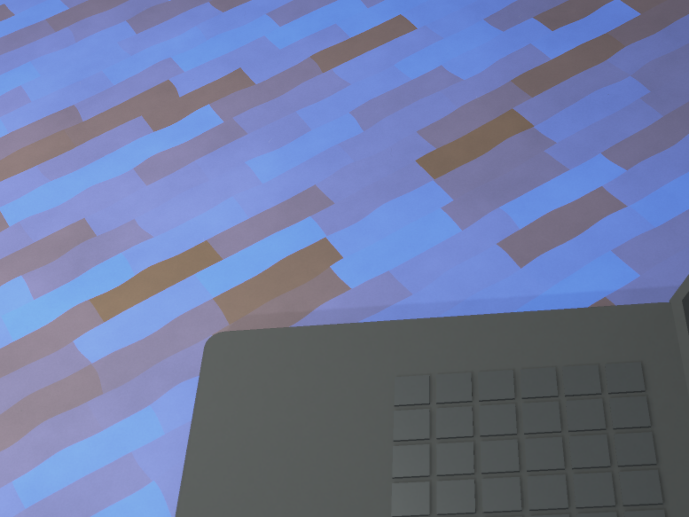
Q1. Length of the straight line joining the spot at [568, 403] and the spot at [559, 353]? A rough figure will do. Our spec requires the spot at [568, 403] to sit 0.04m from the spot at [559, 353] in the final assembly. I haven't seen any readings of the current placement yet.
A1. 0.03m

